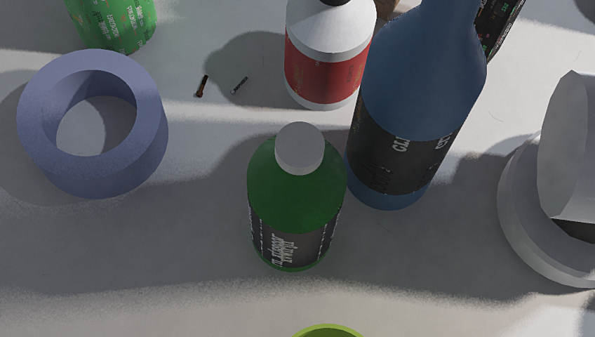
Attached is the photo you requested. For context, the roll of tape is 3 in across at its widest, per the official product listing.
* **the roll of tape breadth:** 3 in
